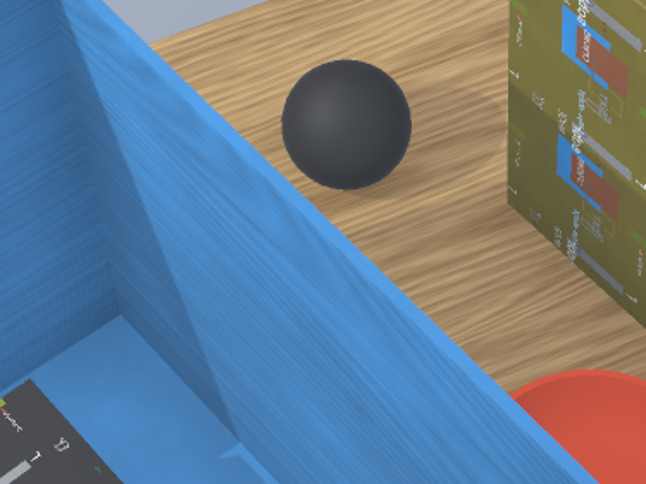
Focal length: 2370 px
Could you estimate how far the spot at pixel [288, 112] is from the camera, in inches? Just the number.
40.9

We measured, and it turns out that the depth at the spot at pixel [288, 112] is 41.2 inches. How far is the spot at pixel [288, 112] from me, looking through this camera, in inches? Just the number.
41.2

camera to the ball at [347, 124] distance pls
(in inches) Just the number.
40.6

